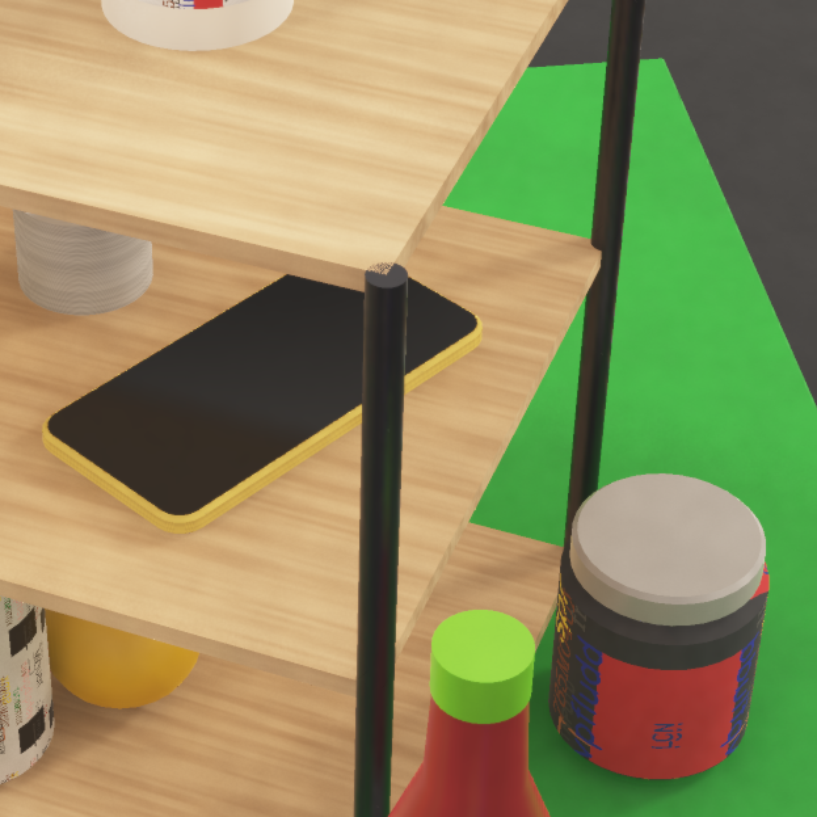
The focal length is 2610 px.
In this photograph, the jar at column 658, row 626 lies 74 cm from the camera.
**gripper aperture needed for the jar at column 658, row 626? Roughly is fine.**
6 cm

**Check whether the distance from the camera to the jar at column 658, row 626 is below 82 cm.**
yes

